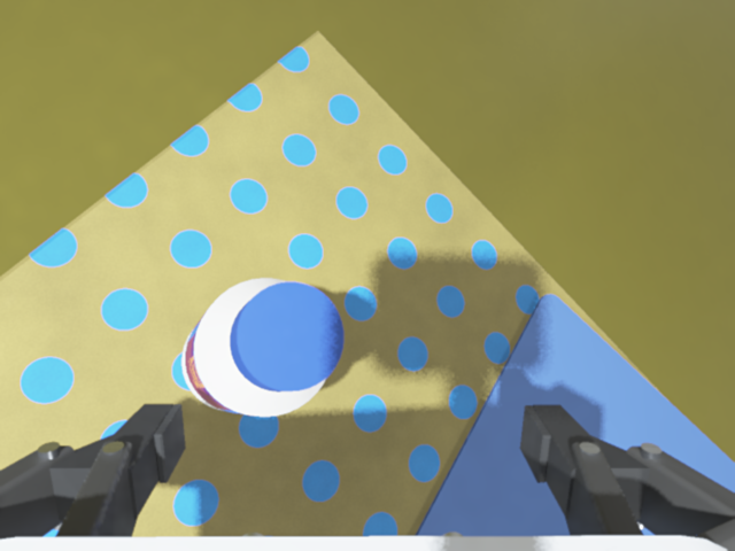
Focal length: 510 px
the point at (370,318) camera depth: 250 mm
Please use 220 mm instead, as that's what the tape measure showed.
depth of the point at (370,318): 220 mm
